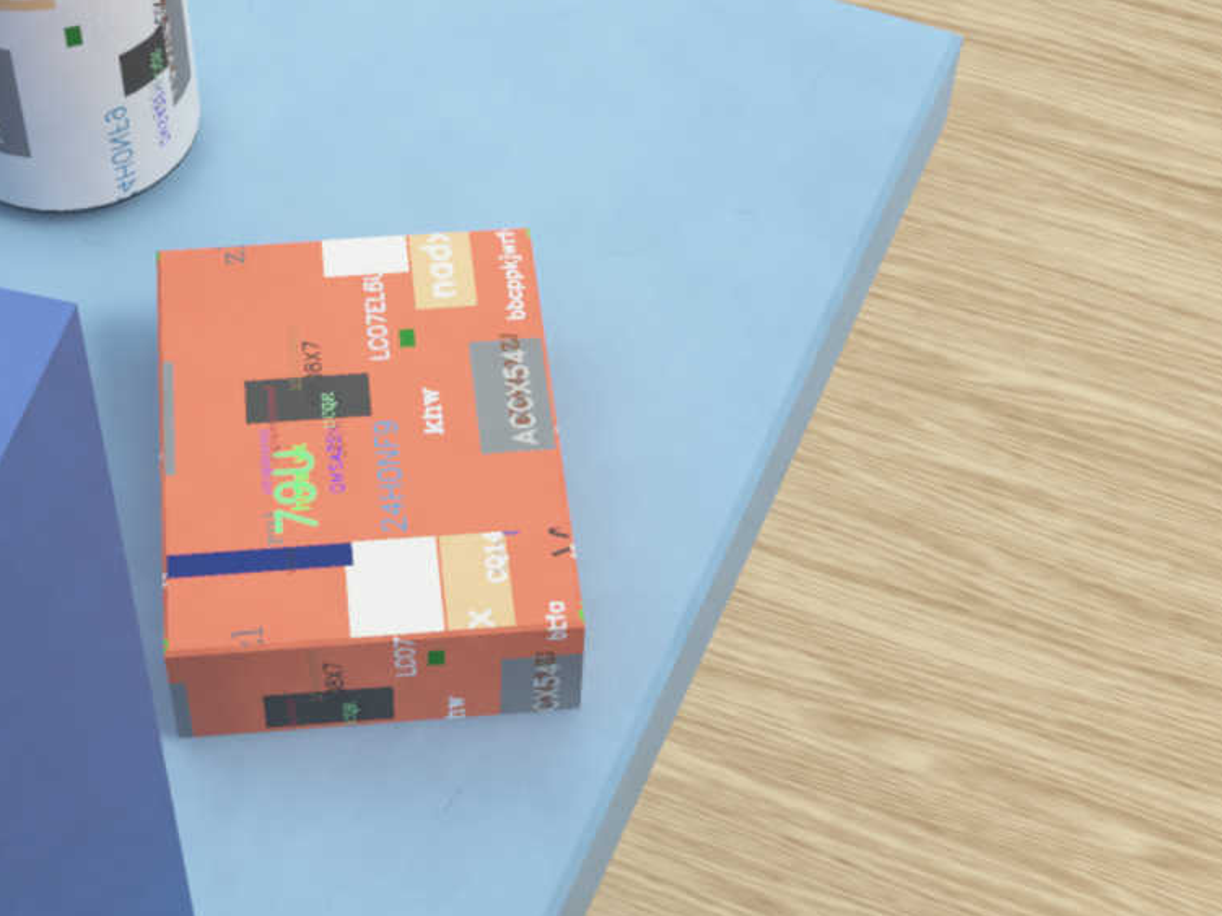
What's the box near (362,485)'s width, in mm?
69 mm

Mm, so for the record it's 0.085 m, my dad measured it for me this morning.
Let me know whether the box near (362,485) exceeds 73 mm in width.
yes

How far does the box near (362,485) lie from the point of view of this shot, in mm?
523 mm

